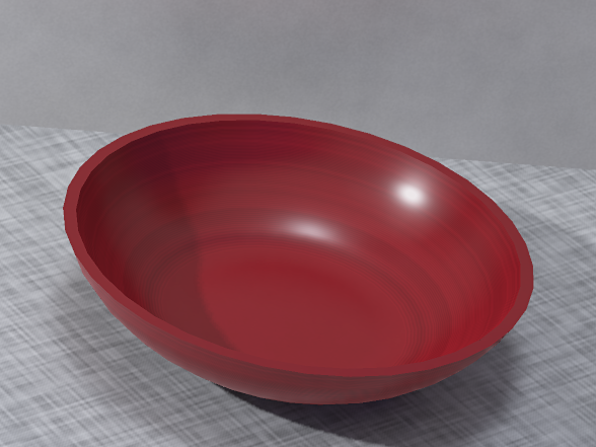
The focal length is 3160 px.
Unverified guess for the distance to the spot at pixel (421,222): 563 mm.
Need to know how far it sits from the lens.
762 mm

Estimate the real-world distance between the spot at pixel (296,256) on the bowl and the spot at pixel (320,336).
33 mm

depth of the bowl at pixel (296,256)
761 mm

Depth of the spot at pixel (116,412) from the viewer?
702 mm

